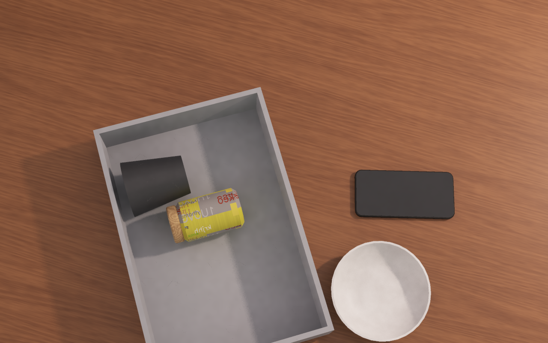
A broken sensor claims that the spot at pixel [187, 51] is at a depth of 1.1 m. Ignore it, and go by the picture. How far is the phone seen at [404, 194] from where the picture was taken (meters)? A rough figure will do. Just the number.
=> 1.3
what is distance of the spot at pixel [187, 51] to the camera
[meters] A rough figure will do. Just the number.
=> 1.4
